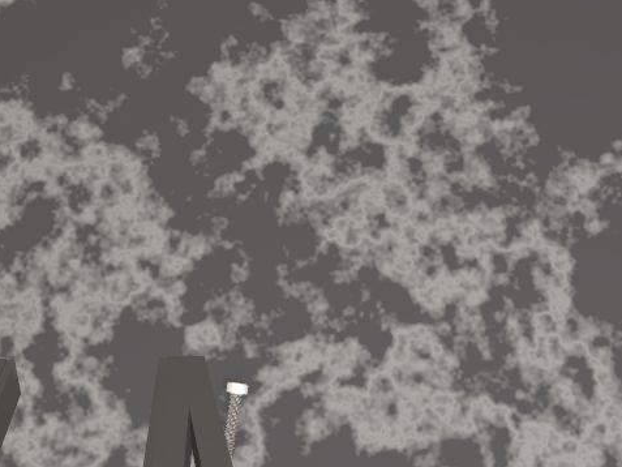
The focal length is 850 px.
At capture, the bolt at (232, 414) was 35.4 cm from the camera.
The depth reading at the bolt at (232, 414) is 35.4 cm.
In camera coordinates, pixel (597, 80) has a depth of 40 cm.
